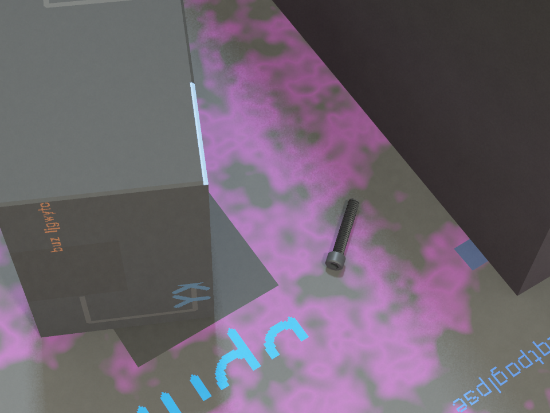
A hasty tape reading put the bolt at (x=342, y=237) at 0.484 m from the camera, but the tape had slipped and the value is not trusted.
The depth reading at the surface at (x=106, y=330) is 0.342 m.
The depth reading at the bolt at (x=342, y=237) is 0.357 m.
